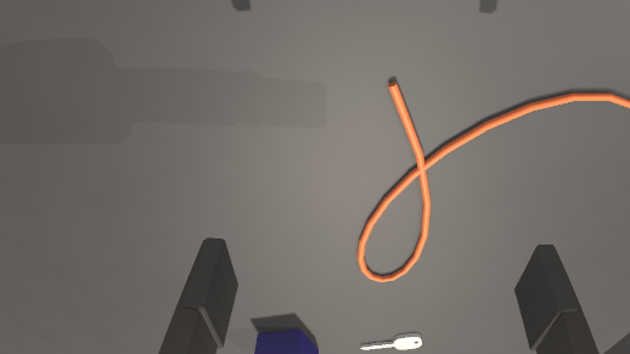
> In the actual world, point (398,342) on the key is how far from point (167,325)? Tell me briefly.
Just about 20.5 cm.
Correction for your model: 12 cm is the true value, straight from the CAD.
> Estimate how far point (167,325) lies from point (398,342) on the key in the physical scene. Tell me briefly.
12 cm
